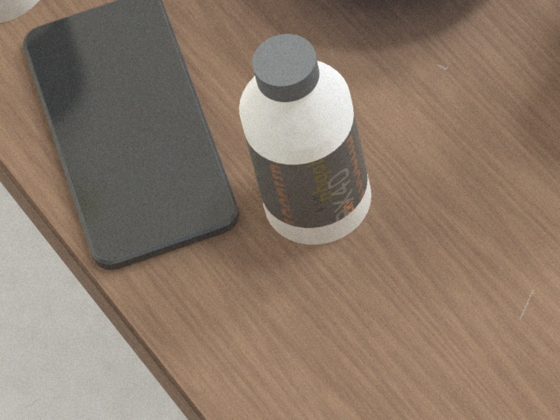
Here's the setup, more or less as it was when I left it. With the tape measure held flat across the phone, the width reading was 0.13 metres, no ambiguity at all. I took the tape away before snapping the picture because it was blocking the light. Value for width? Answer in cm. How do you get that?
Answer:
True size ~ 13.0 cm (as stated)
So the width is 13.0 cm.
